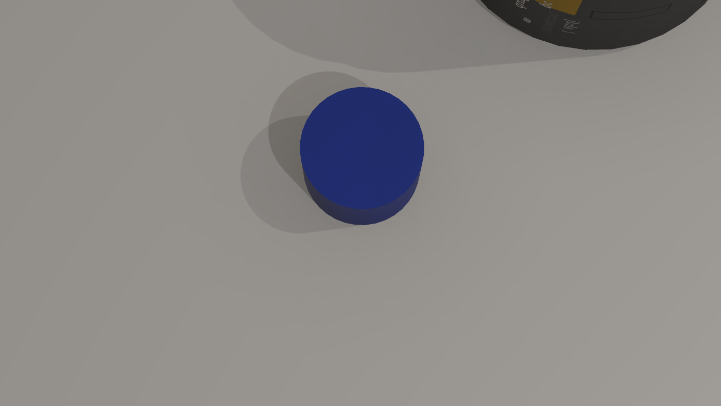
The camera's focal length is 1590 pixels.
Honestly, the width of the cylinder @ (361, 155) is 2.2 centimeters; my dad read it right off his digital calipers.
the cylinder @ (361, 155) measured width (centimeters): 2.2
